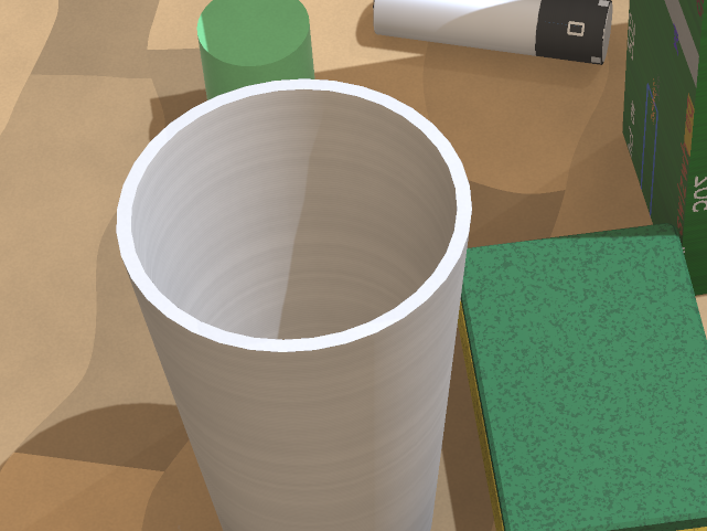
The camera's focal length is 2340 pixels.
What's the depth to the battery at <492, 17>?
About 644 mm
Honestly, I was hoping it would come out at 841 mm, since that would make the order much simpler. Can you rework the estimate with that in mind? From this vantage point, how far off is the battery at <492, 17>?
About 644 mm
